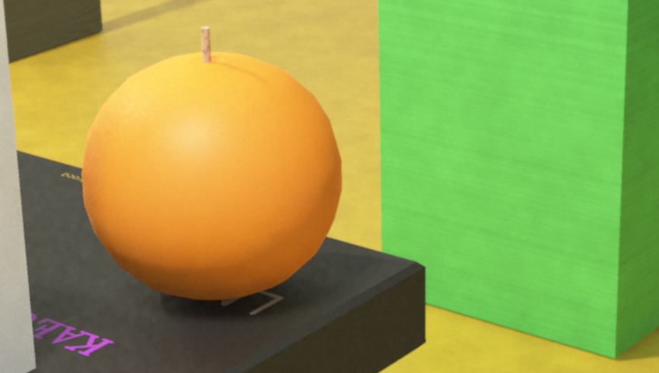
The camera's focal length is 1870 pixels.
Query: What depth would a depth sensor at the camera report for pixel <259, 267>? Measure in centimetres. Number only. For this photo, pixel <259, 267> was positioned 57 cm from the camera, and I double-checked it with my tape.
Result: 57
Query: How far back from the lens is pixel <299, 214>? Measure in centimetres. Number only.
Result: 56.8
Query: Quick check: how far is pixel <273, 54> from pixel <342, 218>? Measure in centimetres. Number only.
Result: 81
